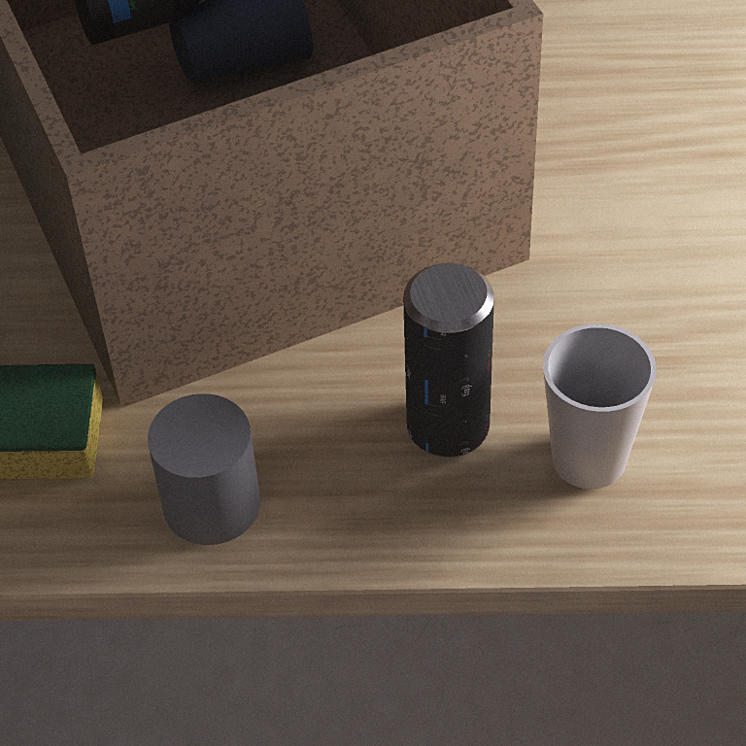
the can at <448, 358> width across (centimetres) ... 5.2
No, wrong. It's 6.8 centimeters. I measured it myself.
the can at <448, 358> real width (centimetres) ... 6.8
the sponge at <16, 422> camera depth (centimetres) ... 149.6
